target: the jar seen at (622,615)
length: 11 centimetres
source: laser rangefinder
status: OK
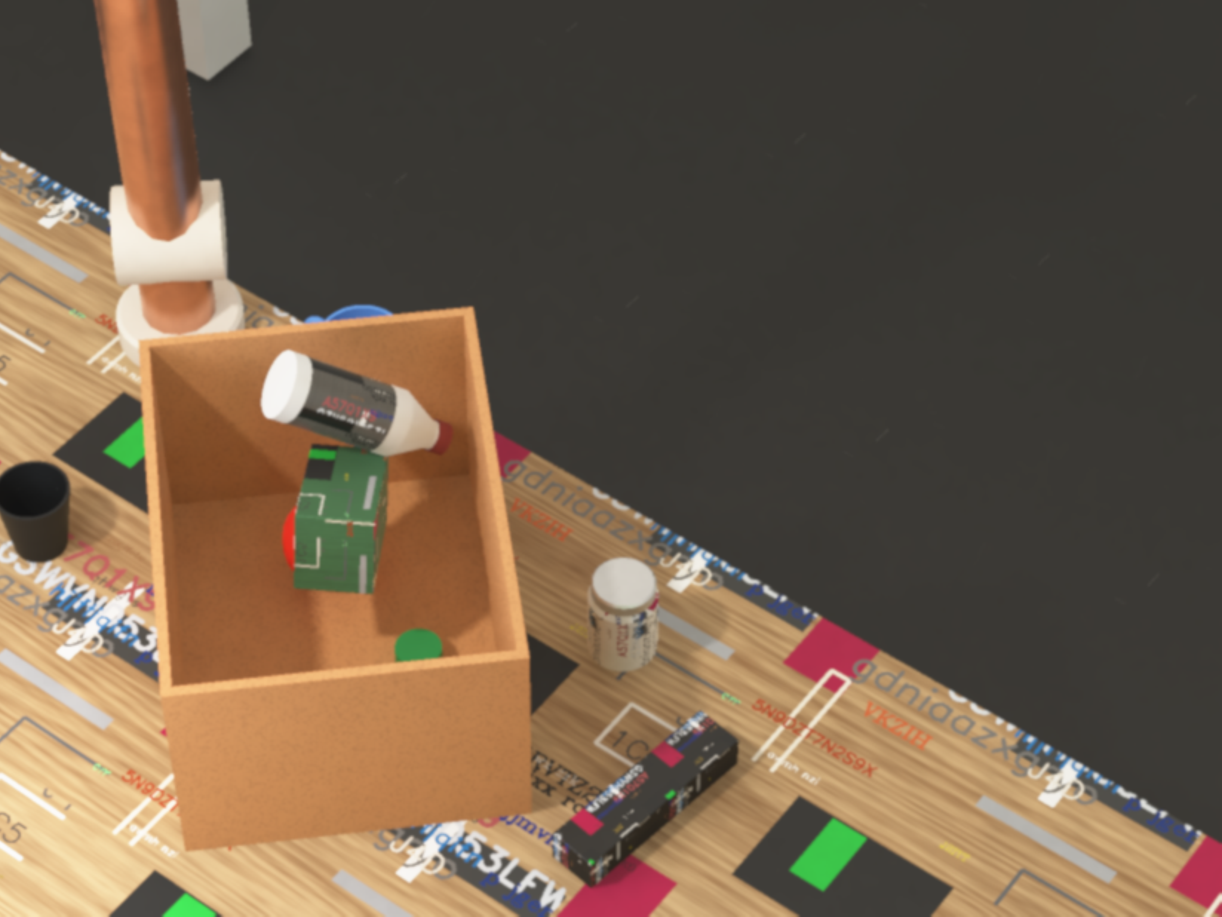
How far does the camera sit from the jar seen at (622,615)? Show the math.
True span ≈ 11.0 cm (from the question)
Edge pixels: (622, 558), (622, 669)
Span in the image = 669 - 558 = 111 px
Focal length ≈ 3160 px
Depth = focal length * true span / span in the image = 3160 * 11.0 / 111 = 313.2 cm
